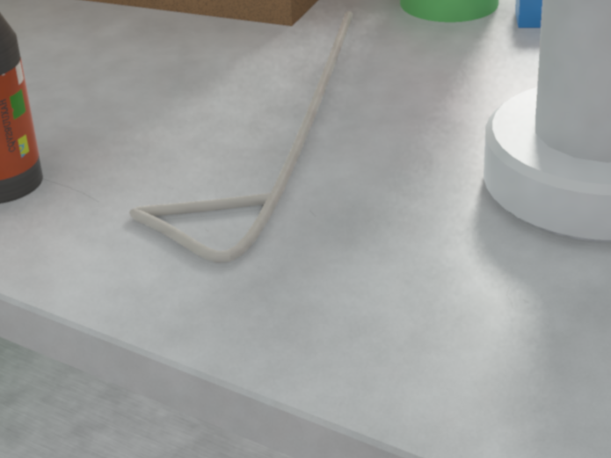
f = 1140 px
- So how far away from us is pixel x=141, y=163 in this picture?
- 26.8 inches
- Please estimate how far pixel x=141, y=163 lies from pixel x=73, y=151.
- 1.8 inches
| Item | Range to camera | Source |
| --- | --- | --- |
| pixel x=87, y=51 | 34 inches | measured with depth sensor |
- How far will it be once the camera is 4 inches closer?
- 30 inches
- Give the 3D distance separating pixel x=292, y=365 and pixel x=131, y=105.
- 11.9 inches
